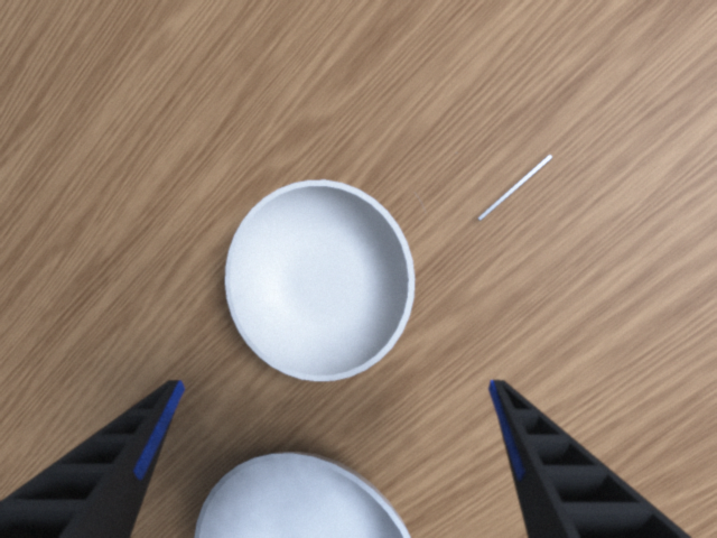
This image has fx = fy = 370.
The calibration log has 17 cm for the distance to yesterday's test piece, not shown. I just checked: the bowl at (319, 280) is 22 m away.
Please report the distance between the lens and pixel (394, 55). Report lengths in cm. I'd estimate 21.1 cm.
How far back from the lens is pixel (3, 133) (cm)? Depth: 28.8 cm.
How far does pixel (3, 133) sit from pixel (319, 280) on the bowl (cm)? They're about 28.6 cm apart.
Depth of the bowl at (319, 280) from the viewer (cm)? That 22 m doesn't fit this picture. I'd estimate 22.2 cm.
